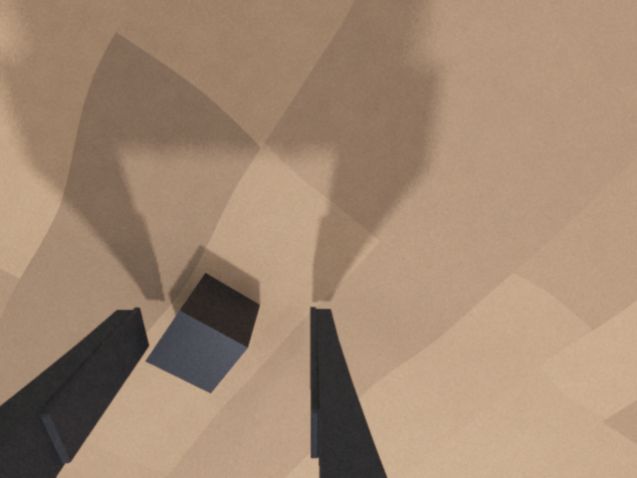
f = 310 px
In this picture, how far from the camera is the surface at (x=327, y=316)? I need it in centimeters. approx. 10.8cm
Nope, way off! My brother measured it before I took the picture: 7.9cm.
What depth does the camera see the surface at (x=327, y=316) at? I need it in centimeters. 7.9cm
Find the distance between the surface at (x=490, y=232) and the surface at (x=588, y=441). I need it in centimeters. approx. 10.6cm
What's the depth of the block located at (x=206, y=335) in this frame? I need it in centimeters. approx. 7.8cm
